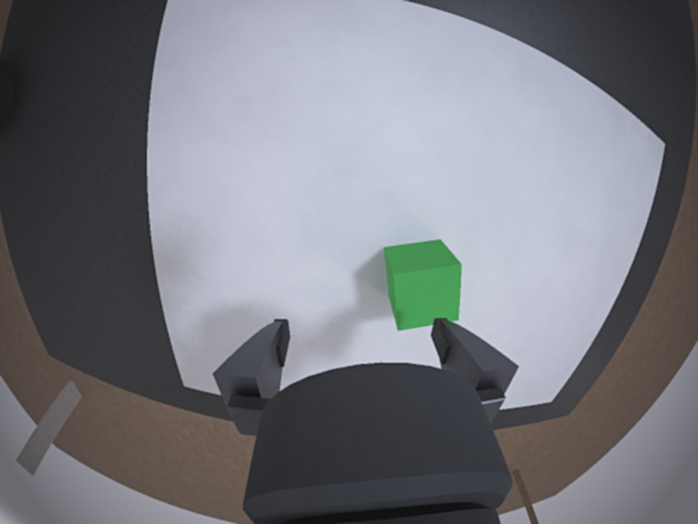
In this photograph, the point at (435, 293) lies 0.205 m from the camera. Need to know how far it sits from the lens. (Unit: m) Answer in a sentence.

The depth is 0.205 m.

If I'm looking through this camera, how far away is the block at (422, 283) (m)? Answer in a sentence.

It's 0.201 m away.

